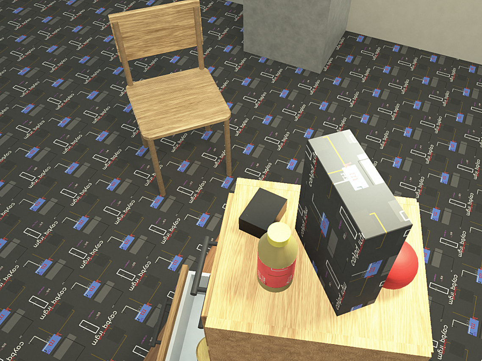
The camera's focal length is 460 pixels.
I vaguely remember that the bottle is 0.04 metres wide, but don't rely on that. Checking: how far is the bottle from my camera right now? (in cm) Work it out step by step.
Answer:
Actual size ~ 5.2 cm
Endpoints: (257, 256), (296, 257)
Size in the image = sqrt((296 - 257)**2 + (257 - 256)**2) = 39 px
Depth = focal length * actual size / size in the image = 460 * 5.2 / 39 = 61.3 cm
